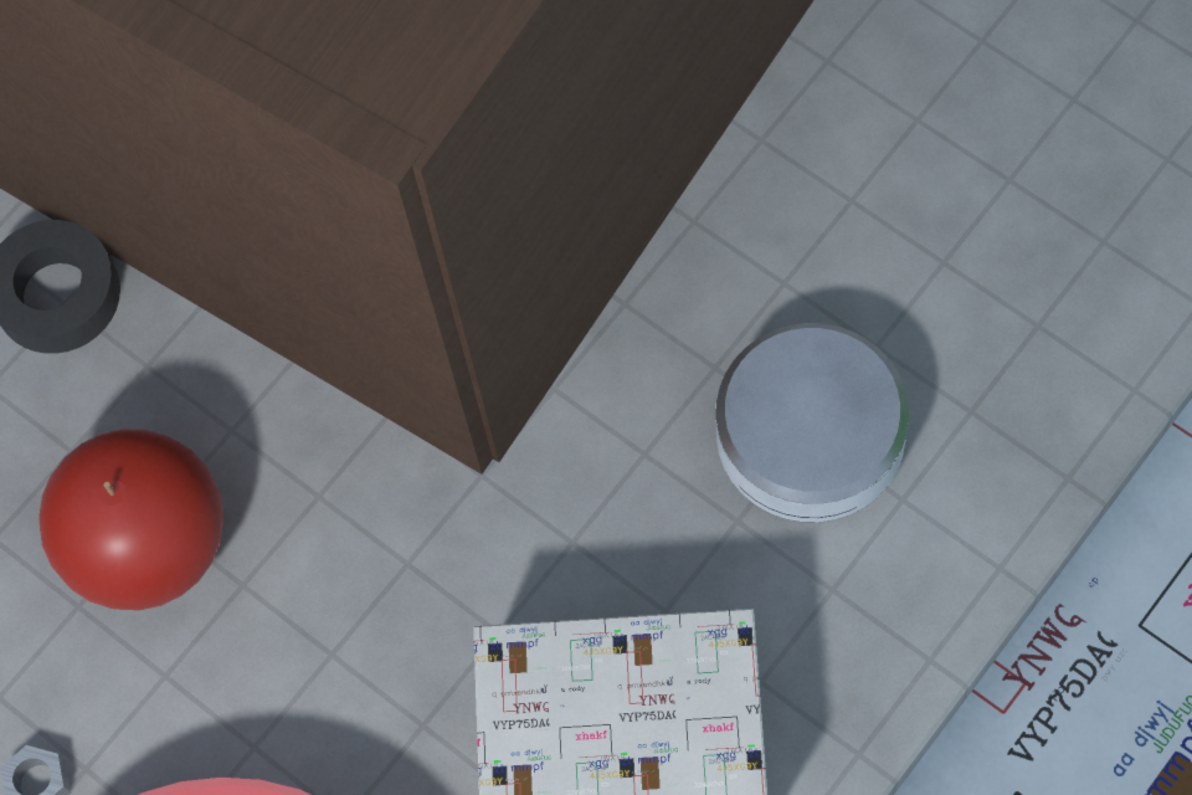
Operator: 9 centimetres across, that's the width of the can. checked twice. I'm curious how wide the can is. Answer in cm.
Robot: 9
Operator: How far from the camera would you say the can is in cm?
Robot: 119.8
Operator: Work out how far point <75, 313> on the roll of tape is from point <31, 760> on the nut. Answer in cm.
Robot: 22.3
